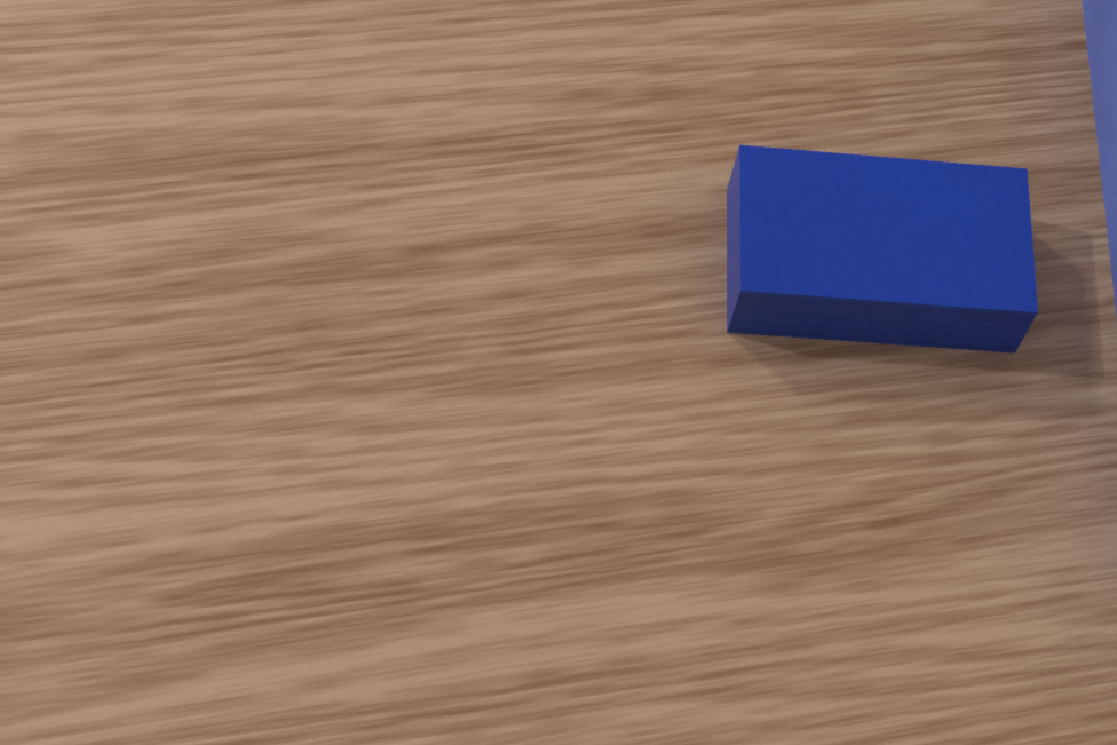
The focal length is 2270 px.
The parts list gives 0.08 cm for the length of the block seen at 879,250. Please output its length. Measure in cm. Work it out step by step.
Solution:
0.08 cm can't be right, so I'll go by the picture.
Depth: about 56.3 cm
Endpoints: (727, 238), (1034, 260)
Size in pixels = sqrt((1034 - 727)^2 + (260 - 238)^2) = 308 px
Physical size = depth * size in pixels / focal length = 56.3 * 308 / 2270 = 7.6 cm
